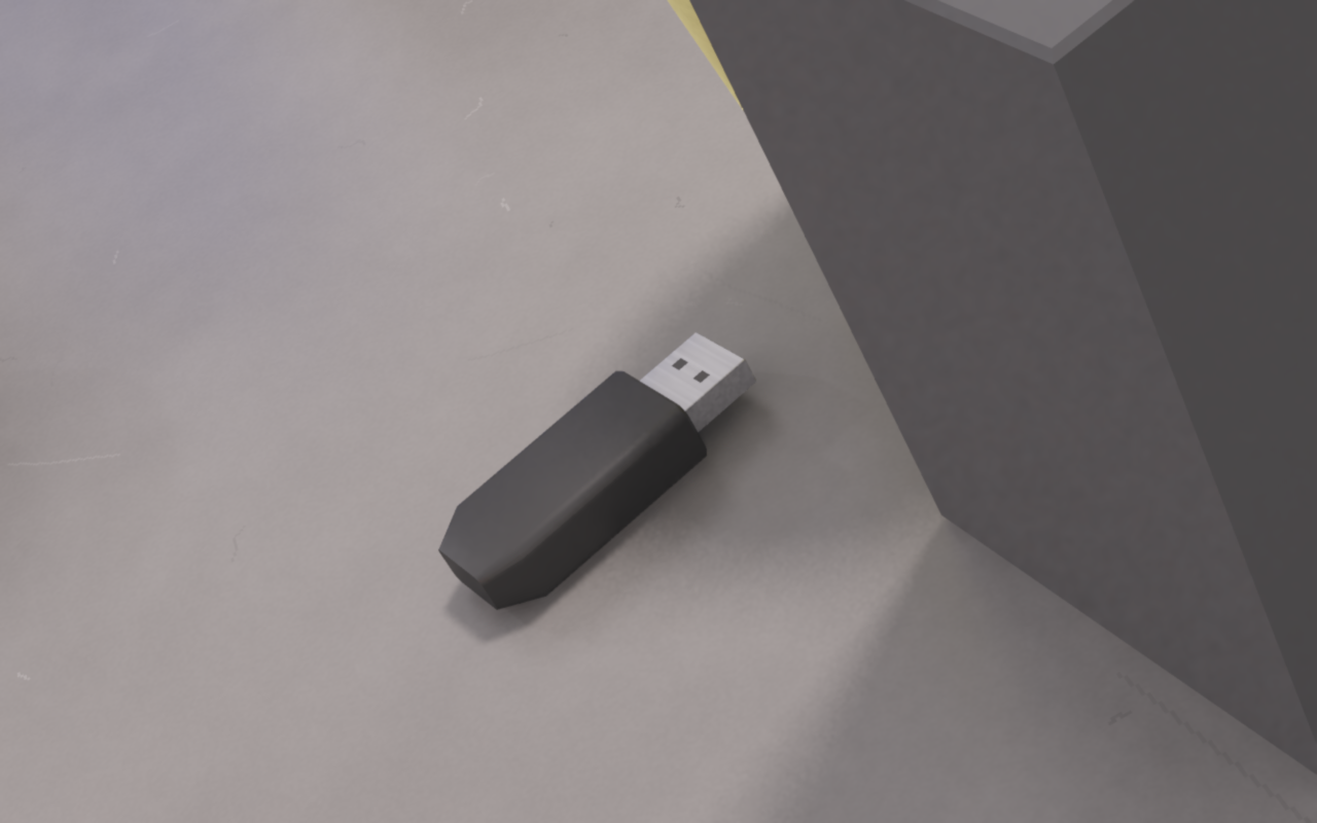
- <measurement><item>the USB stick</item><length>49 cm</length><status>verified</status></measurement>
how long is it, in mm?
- About 49 millimetres, going by the photo. Is 49 cm a typo?
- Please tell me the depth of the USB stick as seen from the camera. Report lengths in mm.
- Estimated at 332 millimetres.
